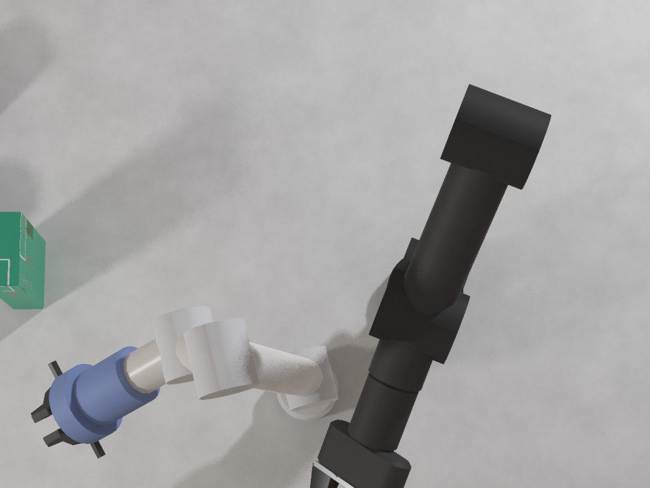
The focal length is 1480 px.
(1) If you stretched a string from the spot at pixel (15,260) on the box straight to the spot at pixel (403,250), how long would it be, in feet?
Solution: 1.7 feet
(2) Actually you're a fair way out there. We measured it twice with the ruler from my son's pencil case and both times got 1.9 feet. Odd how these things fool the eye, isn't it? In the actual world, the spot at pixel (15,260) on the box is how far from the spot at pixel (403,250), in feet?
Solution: 1.9 feet
